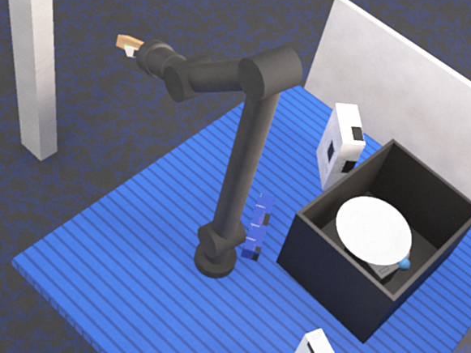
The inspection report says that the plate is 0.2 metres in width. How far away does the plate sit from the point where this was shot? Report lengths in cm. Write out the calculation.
Physical size = 20.0 cm (from the question)
Edge pixels: (340, 210), (408, 251)
Apparent size = sqrt((408 - 340)**2 + (251 - 210)**2) = 79 px
Focal length ~ 690 px
Depth = focal length * physical size / apparent size = 690 * 20.0 / 79 = 174.7 cm
